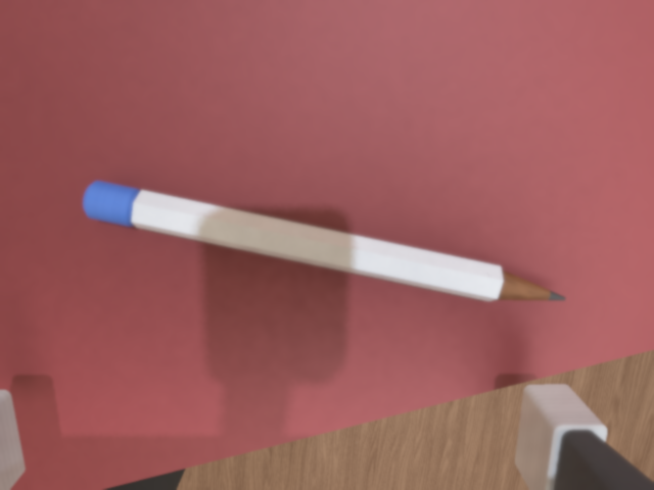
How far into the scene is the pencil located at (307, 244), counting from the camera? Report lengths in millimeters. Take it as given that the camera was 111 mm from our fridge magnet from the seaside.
106 mm
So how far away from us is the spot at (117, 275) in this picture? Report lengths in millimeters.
118 mm
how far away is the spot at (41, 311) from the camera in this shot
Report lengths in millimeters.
120 mm
